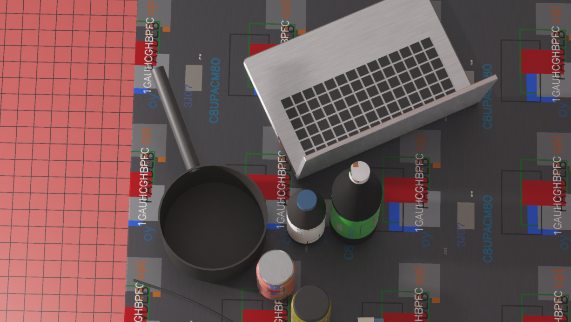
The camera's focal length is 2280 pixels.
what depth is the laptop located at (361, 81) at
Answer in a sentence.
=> The z-distance from the camera to the laptop located at (361, 81) is 3.66 m.
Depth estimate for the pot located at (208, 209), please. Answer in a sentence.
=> The pot located at (208, 209) has a depth from the camera of 3.62 m.
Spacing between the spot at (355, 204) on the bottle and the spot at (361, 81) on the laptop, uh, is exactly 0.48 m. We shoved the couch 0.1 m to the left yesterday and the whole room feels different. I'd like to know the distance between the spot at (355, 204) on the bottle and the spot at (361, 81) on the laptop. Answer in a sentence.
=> Between the spot at (355, 204) on the bottle and the spot at (361, 81) on the laptop, the distance is 0.48 m.
